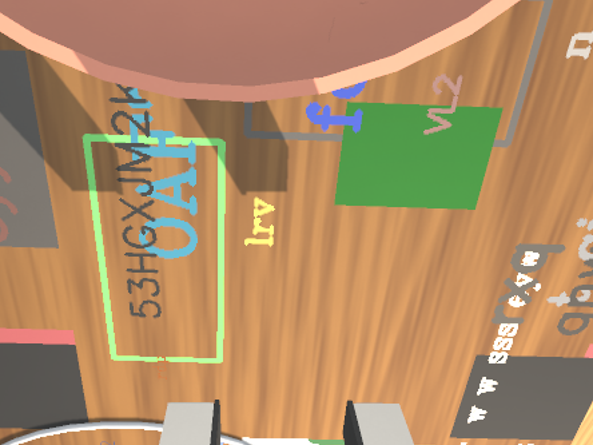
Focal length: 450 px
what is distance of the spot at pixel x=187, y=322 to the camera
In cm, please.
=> approx. 18.4 centimetres
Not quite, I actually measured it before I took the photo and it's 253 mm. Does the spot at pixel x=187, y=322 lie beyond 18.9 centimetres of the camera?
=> yes
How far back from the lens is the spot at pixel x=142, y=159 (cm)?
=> approx. 21 centimetres
